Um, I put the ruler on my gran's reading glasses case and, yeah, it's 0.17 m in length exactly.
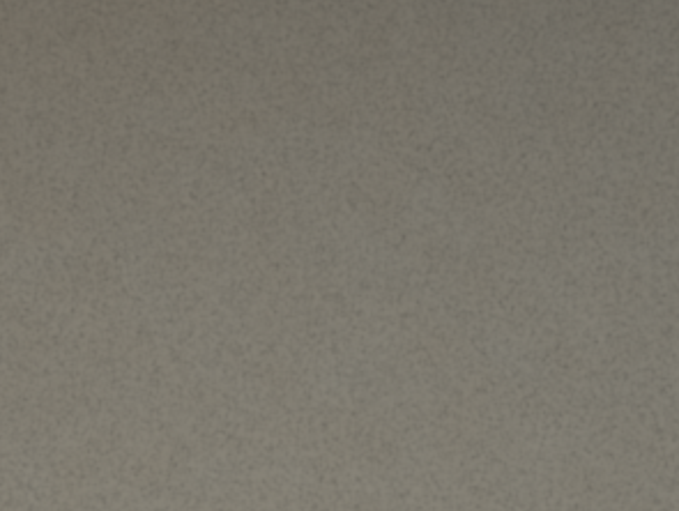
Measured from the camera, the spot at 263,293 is 2.33 m away.
